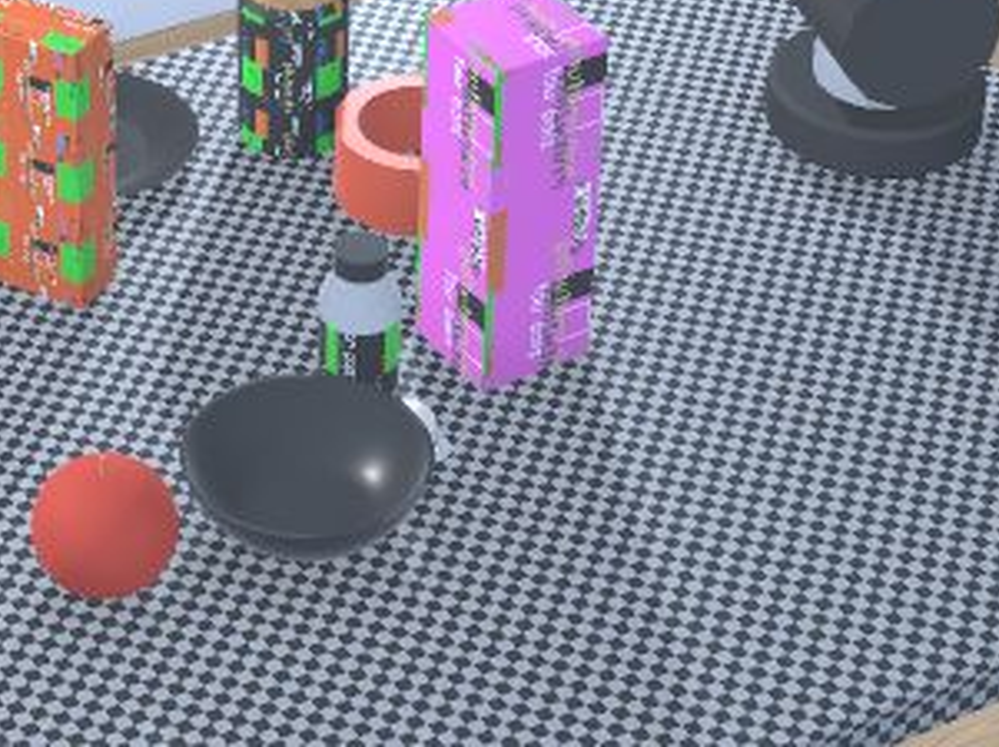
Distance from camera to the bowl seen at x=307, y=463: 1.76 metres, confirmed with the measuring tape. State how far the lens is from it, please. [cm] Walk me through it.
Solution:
Distance = 176.0 cm (as stated)
Answer: 176.0 cm
